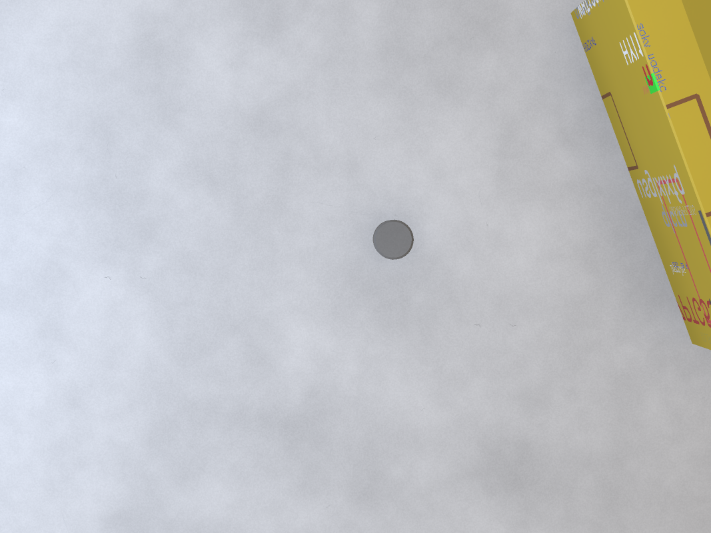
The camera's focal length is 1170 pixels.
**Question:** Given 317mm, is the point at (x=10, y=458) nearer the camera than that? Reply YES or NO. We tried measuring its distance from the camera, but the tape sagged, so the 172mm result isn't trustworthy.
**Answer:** NO

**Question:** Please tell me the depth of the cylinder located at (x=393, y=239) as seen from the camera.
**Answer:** around 561mm

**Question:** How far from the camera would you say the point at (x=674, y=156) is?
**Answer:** around 499mm

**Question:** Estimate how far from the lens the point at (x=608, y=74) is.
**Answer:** around 555mm

